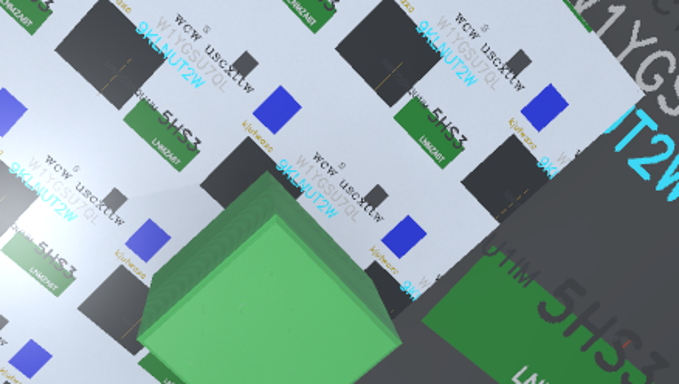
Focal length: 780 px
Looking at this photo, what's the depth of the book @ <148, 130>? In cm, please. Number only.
20.2
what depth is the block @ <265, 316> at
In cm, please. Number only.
17.4
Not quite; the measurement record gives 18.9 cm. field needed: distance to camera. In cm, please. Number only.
18.9
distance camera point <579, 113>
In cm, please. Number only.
23.6
